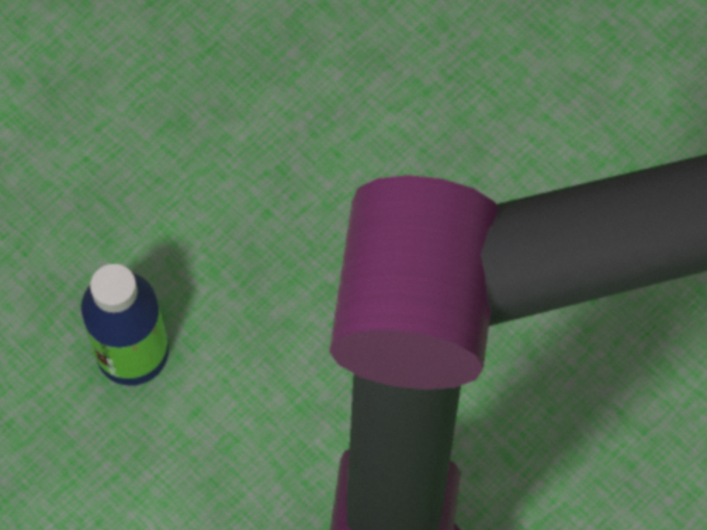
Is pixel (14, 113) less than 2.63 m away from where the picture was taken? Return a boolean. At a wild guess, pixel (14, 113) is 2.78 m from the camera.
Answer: True
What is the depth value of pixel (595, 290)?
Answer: 1.5 m.
